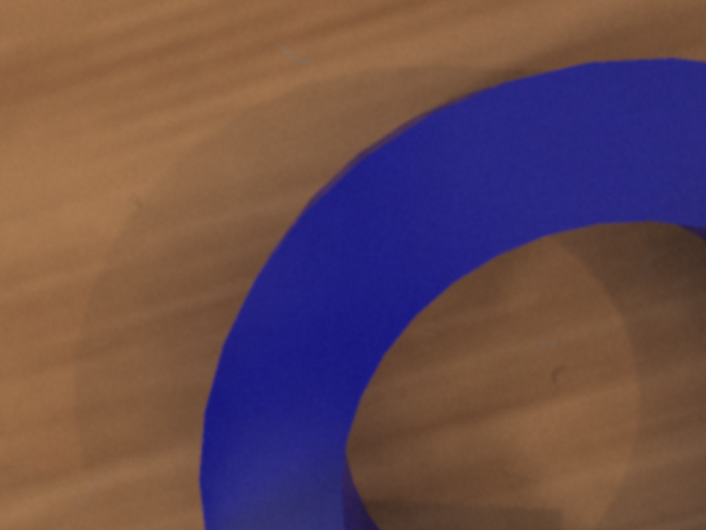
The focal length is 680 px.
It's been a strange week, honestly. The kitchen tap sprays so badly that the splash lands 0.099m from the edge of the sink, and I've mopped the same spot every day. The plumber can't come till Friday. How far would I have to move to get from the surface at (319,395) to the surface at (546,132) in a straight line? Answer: about 0.04m
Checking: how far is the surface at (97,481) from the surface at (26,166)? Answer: about 0.06m
